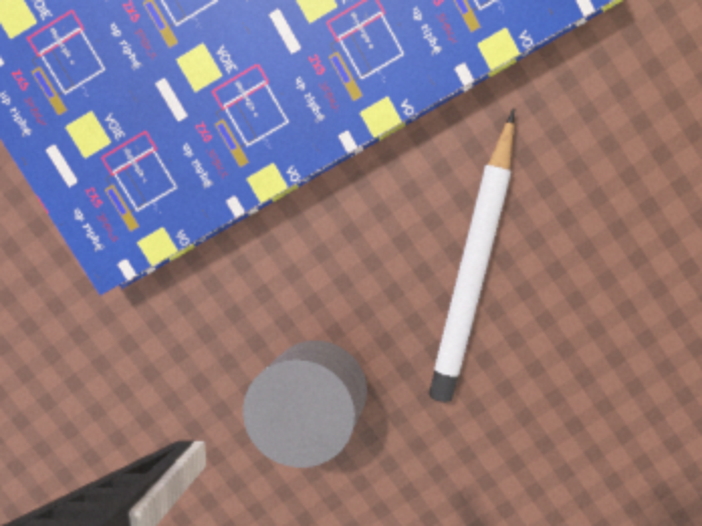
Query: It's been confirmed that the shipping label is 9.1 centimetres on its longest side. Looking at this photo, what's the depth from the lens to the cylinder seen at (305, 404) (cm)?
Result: 27.5
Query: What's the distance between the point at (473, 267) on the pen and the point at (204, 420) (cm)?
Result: 14.2
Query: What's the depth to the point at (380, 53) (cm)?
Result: 26.8
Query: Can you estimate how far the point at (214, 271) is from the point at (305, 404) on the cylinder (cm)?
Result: 7.6
